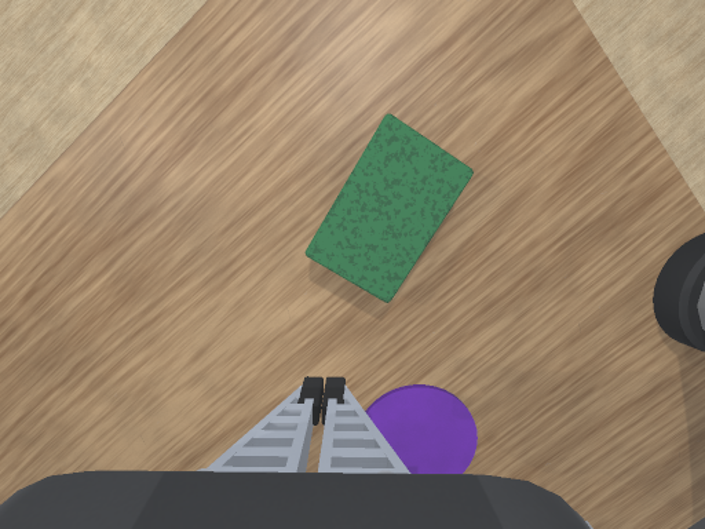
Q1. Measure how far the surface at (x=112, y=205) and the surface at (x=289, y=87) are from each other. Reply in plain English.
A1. Approximately 141 millimeters.

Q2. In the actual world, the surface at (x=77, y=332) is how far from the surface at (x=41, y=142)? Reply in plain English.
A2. It comes to 892 millimeters.

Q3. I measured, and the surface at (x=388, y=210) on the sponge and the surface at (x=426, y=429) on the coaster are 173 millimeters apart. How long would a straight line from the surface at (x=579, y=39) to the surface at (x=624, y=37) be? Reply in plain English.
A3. It comes to 909 millimeters.

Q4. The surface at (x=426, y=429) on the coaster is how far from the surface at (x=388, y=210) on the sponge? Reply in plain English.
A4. The stated value is 173 millimeters.

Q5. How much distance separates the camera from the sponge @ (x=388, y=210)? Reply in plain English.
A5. 167 millimeters from the camera.

